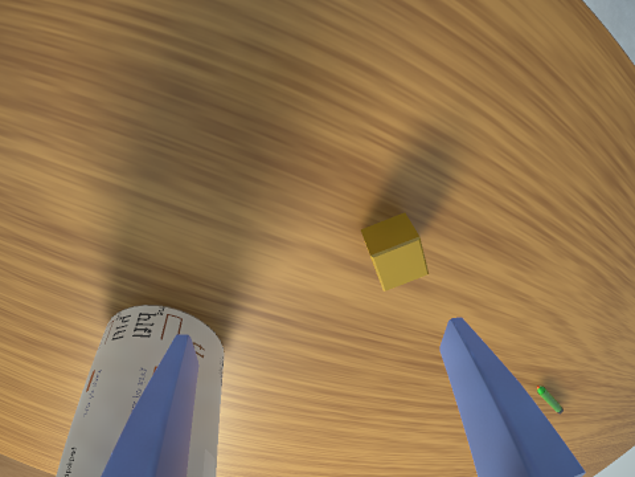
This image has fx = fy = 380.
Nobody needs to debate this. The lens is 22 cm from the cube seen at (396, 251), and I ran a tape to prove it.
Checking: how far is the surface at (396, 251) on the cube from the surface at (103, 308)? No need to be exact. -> 22 cm
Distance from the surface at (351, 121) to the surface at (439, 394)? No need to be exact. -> It comes to 31 cm.
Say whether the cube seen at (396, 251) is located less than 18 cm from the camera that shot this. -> no
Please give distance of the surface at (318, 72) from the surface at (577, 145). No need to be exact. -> It comes to 19 cm.
